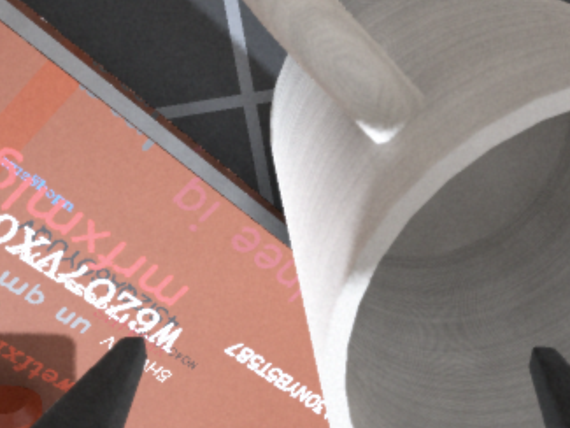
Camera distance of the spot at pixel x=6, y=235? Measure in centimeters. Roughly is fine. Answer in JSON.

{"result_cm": 17}

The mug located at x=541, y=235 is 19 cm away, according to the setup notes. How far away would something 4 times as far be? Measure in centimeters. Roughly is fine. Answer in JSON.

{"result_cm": 76}

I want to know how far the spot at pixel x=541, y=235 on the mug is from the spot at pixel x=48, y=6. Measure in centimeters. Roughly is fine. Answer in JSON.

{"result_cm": 14}

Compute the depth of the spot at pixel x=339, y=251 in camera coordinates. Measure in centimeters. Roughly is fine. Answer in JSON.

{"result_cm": 10}

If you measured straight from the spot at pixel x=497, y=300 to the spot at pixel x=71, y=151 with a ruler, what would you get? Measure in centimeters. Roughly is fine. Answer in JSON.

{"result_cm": 11}

